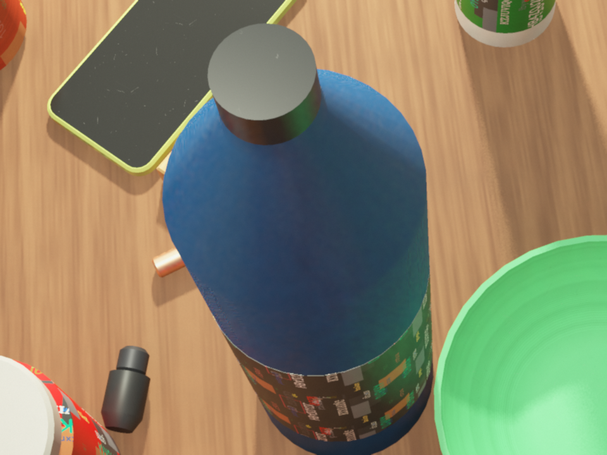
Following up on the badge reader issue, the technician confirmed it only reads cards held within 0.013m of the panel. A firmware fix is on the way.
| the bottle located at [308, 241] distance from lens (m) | 0.389 |
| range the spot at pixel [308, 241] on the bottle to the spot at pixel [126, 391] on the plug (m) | 0.263 |
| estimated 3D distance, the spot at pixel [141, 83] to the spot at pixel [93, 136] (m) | 0.039 |
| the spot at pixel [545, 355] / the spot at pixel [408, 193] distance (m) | 0.246 |
